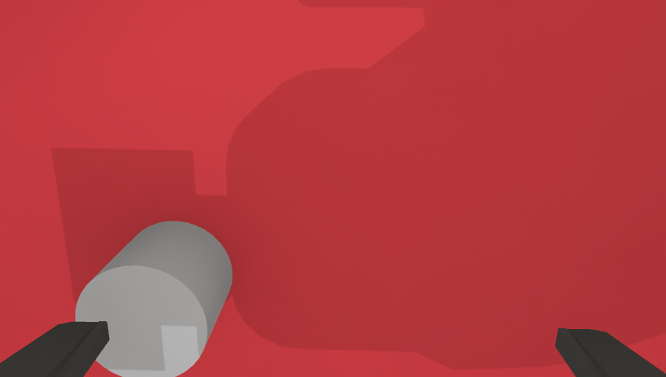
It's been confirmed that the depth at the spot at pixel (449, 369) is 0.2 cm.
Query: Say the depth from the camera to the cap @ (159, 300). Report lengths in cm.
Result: about 9.7 cm
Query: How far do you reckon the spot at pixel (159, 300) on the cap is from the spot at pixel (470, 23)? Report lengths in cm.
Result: about 8.2 cm
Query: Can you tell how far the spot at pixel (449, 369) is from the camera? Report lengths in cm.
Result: It looks closer to 12.8 cm, so I'd double-check that 0.2 cm.
